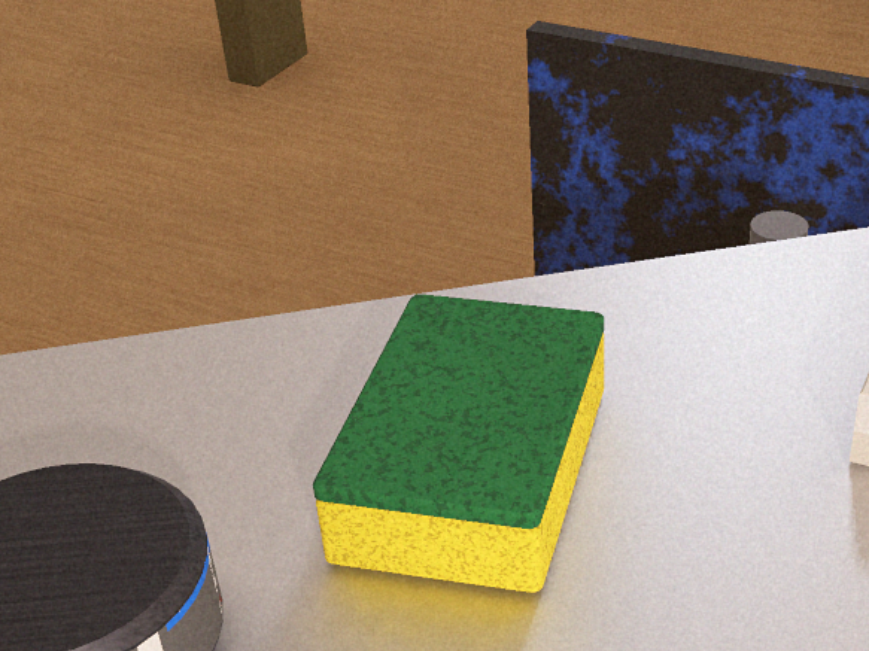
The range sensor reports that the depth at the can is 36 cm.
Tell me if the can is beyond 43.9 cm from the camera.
no
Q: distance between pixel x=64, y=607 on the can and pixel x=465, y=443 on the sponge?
12.1 cm
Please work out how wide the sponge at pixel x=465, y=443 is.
7.4 cm
